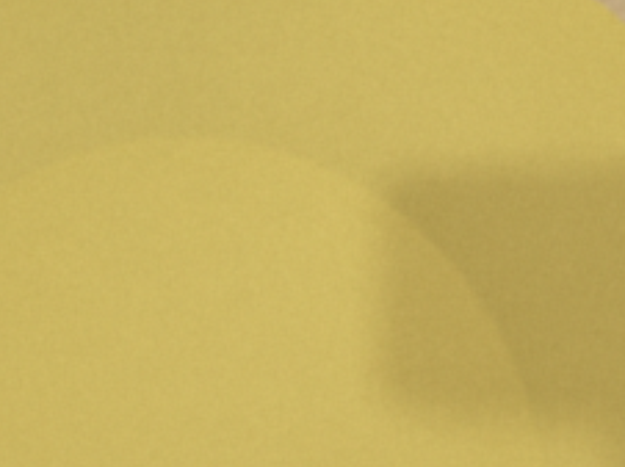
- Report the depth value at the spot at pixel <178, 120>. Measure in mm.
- I'd estimate 163 millimetres.
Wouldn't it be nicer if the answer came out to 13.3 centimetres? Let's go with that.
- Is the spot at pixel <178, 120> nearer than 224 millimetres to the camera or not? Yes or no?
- yes
